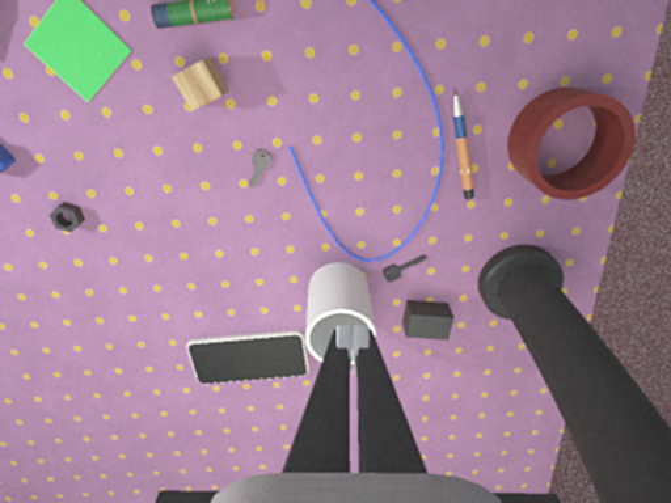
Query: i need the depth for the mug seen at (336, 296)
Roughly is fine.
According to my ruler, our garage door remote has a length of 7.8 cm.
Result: 43 cm
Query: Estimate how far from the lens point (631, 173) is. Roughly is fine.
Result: 122 cm
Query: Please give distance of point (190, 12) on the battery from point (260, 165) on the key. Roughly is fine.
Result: 14 cm
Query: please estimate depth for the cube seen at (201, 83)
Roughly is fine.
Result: 38 cm
